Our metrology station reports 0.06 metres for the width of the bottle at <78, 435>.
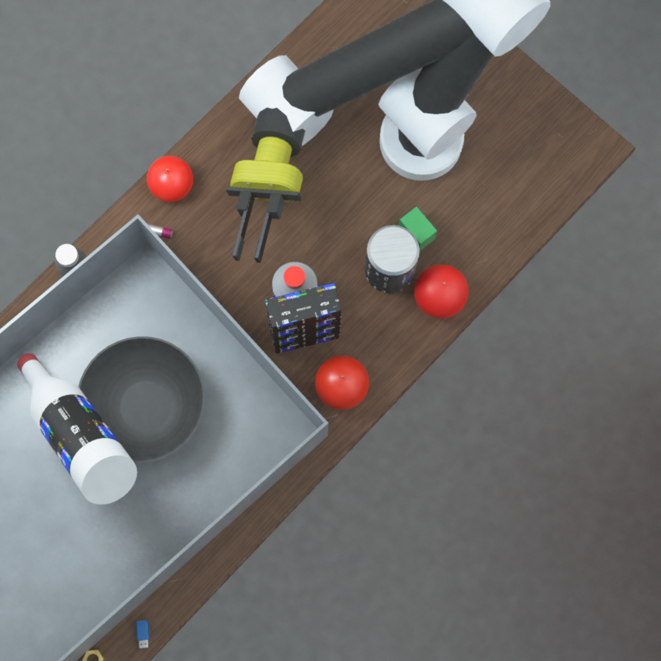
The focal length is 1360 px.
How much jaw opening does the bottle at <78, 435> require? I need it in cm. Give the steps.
True size = 6.0 cm (given)
There's nothing to calculate: the width is 6.0 cm.
